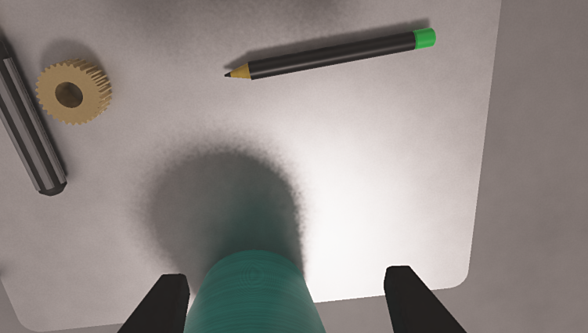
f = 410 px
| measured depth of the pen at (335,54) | 18.6 cm |
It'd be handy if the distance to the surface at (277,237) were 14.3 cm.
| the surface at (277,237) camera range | 23.2 cm |
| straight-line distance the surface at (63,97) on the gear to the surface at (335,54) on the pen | 12.5 cm |
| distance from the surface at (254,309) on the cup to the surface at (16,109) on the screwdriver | 13.8 cm |
